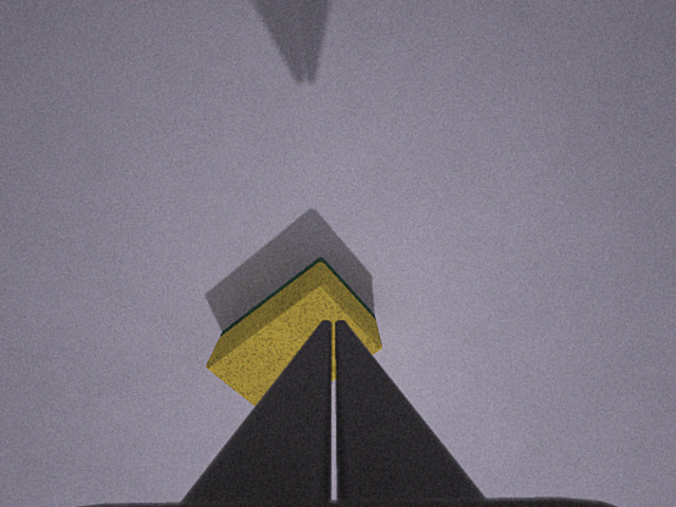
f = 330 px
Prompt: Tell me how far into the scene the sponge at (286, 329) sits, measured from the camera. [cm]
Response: 17.3 cm

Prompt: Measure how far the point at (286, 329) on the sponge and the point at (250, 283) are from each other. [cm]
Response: 4.3 cm

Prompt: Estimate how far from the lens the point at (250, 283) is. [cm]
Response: 20 cm

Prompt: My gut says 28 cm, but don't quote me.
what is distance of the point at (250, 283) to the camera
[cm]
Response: 20 cm

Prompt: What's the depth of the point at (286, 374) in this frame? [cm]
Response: 8.5 cm

